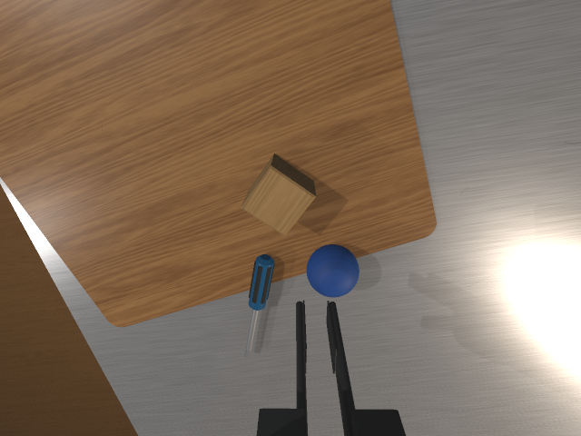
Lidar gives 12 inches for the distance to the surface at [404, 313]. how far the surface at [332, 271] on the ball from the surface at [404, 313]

4.4 inches

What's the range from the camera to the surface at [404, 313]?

12 inches

